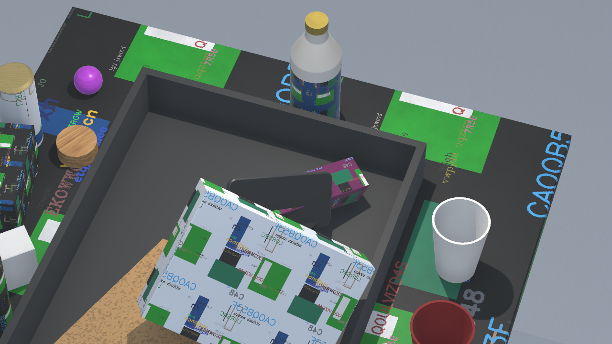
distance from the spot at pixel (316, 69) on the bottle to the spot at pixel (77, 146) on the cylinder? They're about 34 cm apart.
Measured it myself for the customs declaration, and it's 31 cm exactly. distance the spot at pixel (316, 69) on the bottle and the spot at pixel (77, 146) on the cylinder 31 cm
